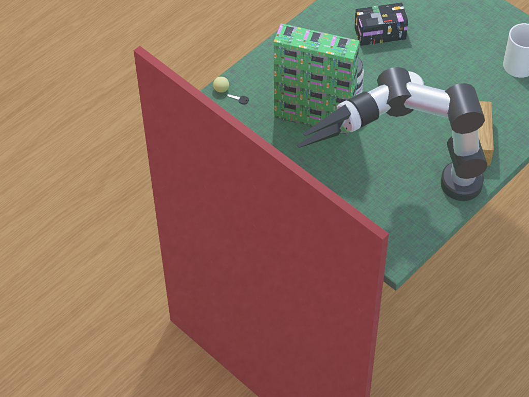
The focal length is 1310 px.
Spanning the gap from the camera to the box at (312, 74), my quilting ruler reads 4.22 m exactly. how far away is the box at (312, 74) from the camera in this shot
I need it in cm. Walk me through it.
Depth = 422.0 cm (given)
There's nothing to calculate: the depth is 422.0 cm.
